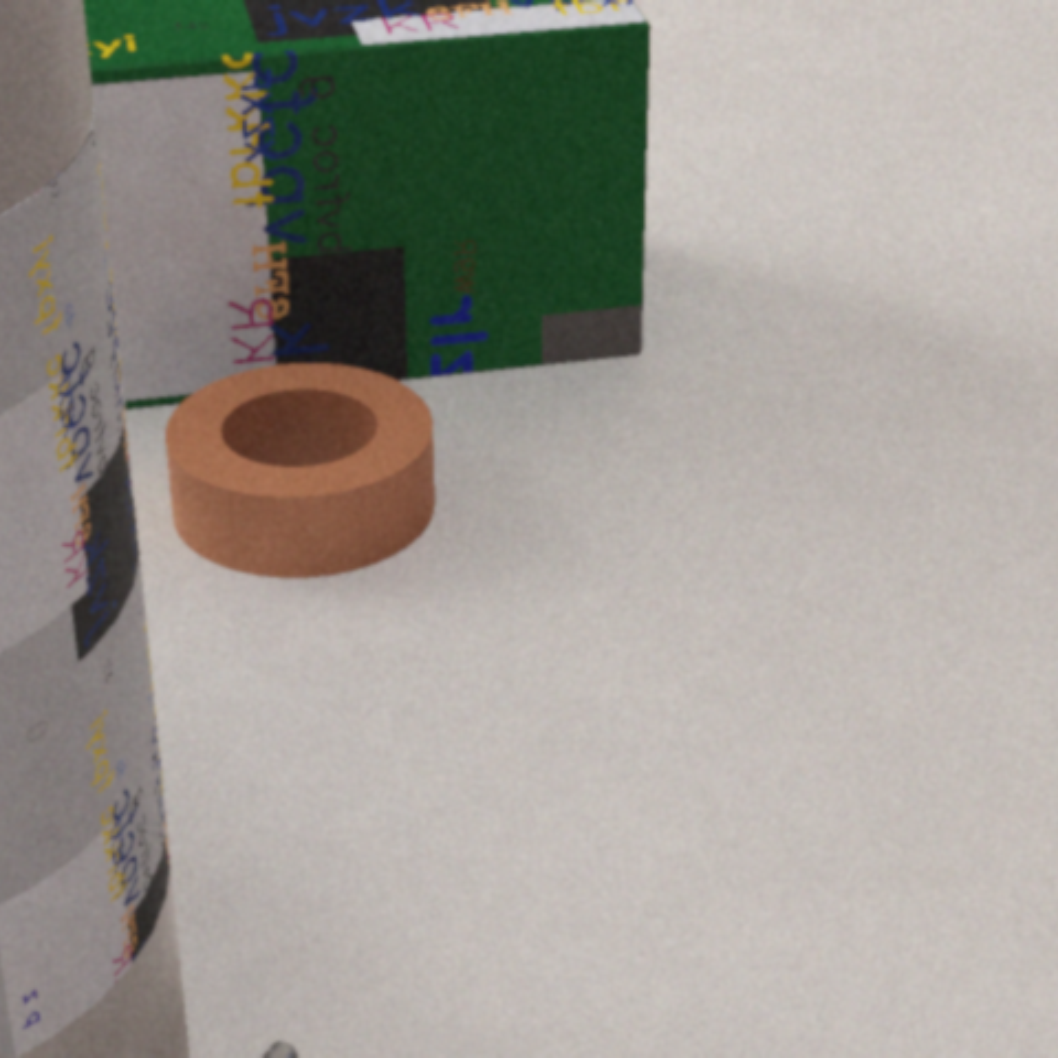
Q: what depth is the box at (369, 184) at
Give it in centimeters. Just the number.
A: 52.9
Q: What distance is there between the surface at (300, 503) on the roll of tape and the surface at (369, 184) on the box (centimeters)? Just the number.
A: 8.6
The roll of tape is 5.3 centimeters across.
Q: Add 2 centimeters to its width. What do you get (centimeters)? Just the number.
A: 7.3
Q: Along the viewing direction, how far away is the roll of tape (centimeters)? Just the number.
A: 47.9
